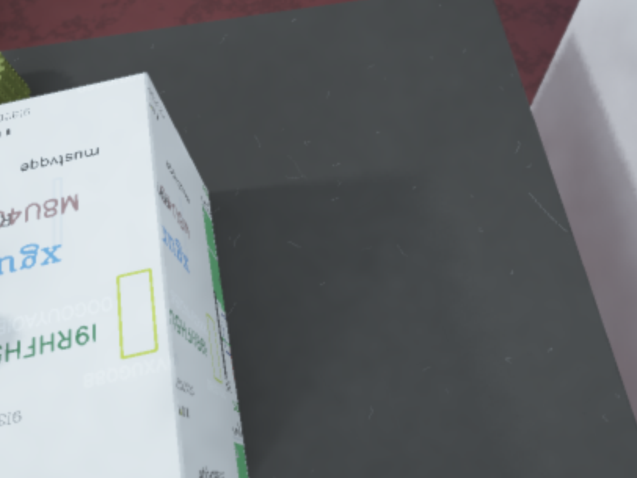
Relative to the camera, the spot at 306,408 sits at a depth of 0.182 m.
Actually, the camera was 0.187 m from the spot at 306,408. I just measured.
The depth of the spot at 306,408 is 0.187 m.
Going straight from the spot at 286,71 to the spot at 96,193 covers 0.151 m.
